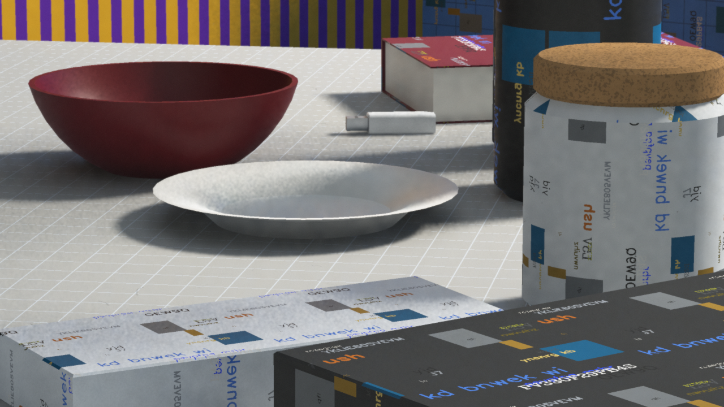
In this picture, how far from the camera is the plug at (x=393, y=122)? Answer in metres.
~1.46 meters
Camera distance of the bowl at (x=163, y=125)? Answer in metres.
~1.297 meters
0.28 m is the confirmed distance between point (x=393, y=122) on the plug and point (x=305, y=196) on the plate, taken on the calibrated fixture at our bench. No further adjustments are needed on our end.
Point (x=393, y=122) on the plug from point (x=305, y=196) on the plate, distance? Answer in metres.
0.28 meters
